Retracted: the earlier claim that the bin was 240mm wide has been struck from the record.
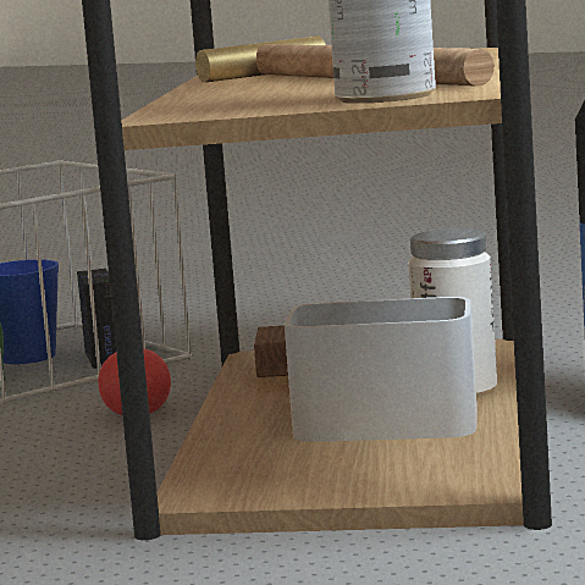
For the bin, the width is 137mm.
